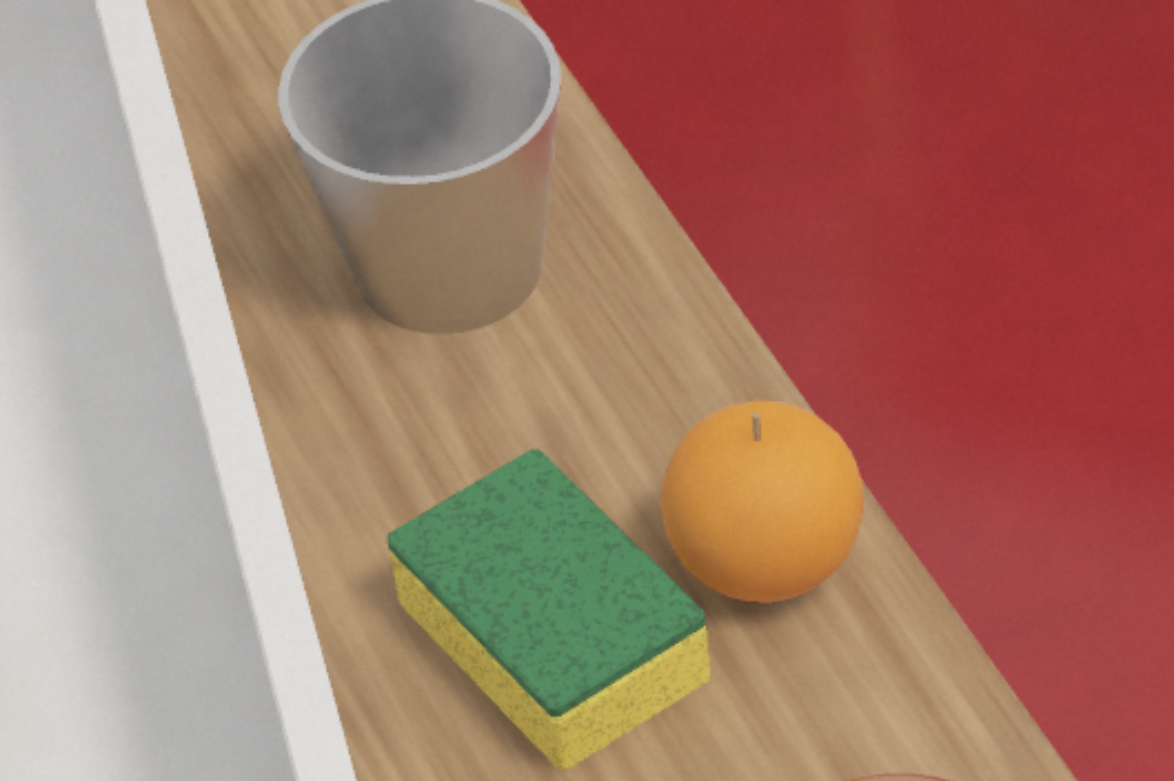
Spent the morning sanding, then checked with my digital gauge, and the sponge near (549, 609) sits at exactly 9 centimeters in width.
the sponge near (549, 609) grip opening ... 9 centimeters
